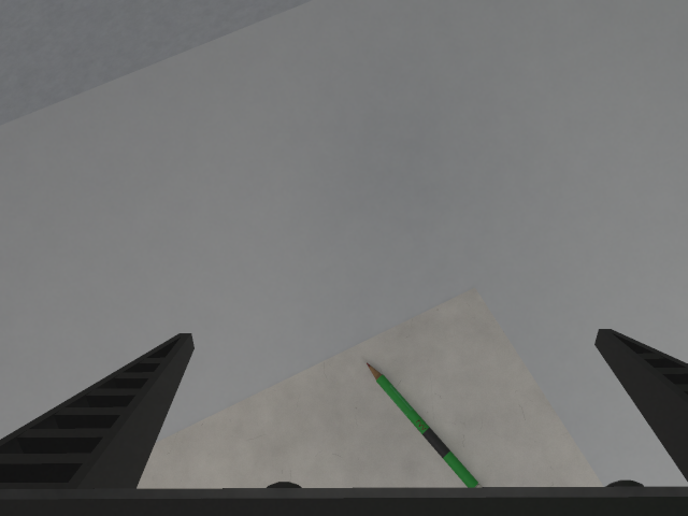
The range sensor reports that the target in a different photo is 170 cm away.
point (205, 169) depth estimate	57.2 cm
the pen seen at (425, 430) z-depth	36.7 cm
